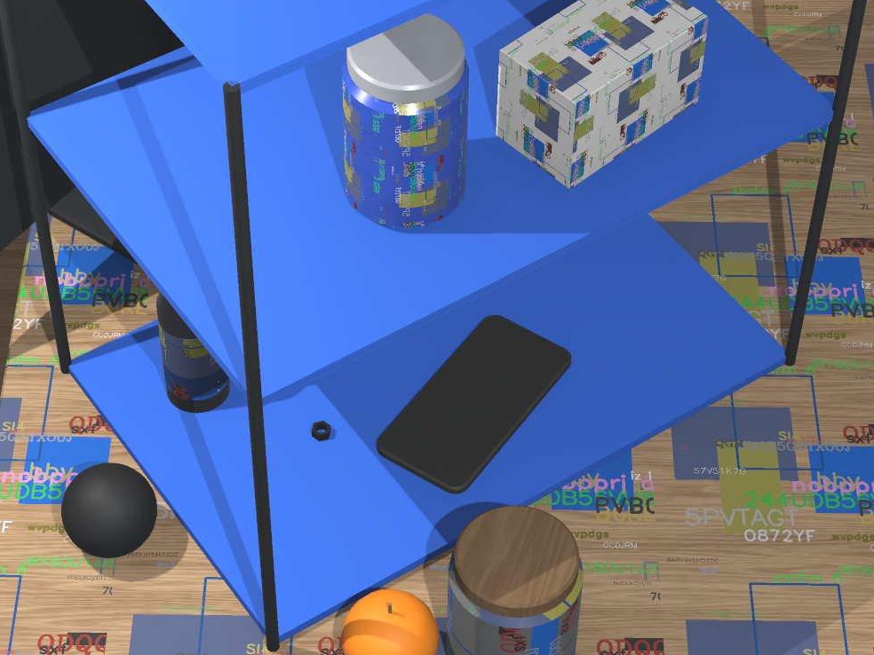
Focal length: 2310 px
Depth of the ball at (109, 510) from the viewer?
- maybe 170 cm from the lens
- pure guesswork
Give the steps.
Real size: about 6.5 cm
Endpoints: (61, 510), (156, 510)
Size in the image = 156 - 61 = 95 px
Distance from the camera = focal length * real size / size in the image = 2310 * 6.5 / 95 = 158.1 cm
